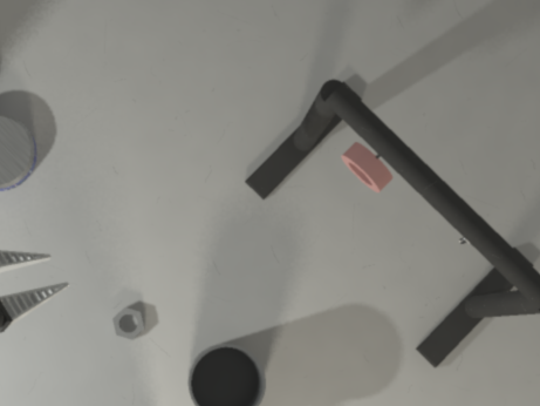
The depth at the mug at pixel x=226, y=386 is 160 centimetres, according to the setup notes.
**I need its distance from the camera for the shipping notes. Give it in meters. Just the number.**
1.6

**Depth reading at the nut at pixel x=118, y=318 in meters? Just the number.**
1.59

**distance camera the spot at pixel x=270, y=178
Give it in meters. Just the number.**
1.62

